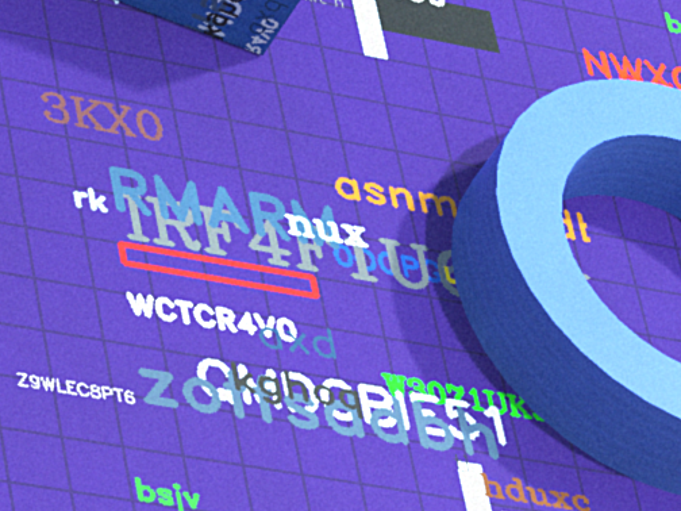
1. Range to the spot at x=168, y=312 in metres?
Maybe 1.32 metres.
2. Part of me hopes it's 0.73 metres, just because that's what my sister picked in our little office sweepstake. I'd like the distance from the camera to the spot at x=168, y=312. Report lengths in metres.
1.32 metres or so.
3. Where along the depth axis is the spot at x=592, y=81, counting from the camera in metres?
Close to 1.4 metres.
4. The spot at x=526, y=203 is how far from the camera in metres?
1.36 metres or so.
